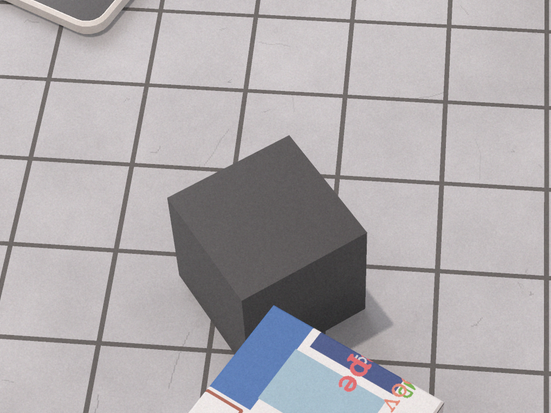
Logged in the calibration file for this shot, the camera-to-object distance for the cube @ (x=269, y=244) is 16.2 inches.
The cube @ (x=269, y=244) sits 16.2 inches from the camera.
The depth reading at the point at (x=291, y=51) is 19.6 inches.
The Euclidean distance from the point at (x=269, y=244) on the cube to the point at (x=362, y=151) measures 2.9 inches.
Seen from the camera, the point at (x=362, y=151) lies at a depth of 18.7 inches.
